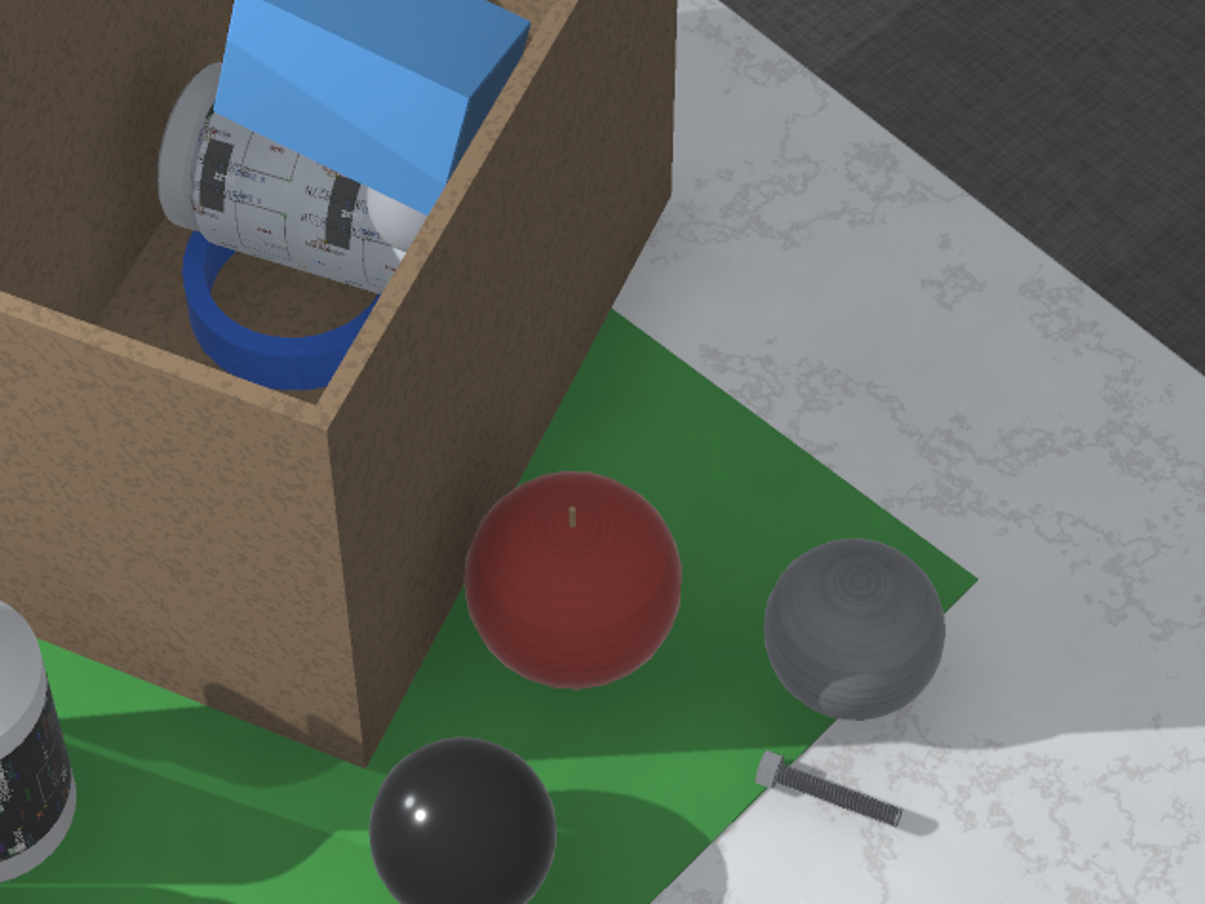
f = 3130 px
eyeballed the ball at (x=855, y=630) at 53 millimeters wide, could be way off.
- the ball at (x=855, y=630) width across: 65 millimeters
